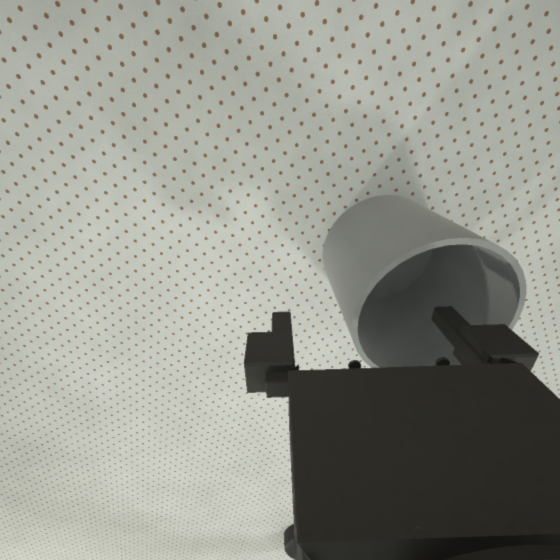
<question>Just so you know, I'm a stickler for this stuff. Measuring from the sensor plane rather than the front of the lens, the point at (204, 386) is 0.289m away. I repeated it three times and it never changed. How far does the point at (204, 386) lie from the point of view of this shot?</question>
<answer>0.289m</answer>
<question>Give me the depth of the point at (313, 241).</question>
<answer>About 0.221m</answer>
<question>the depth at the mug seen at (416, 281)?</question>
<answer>About 0.234m</answer>
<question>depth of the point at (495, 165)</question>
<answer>About 0.199m</answer>
